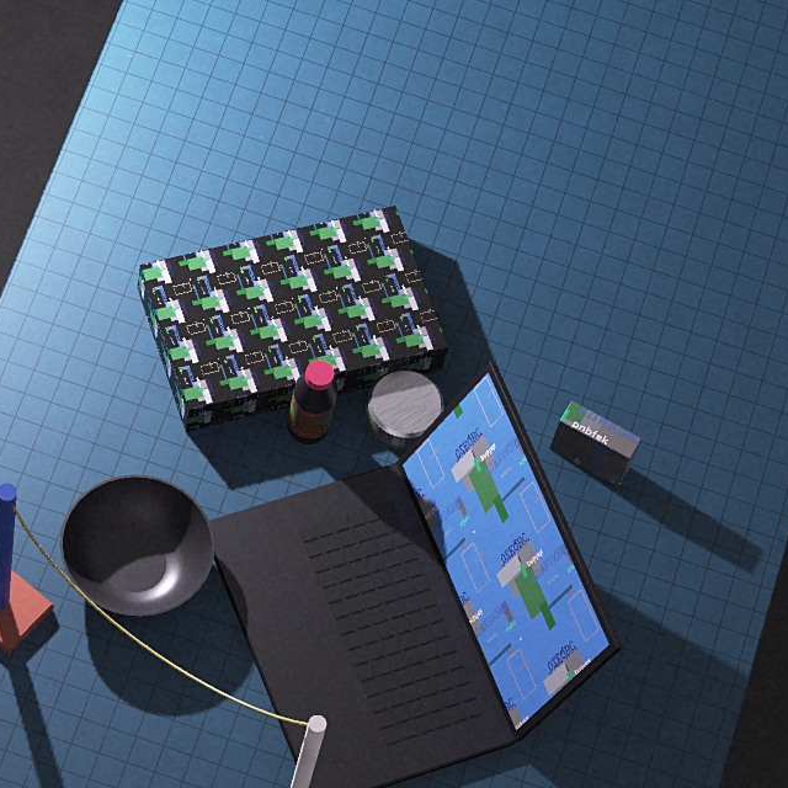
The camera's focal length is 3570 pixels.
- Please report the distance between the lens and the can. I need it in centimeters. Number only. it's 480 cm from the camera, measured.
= 480
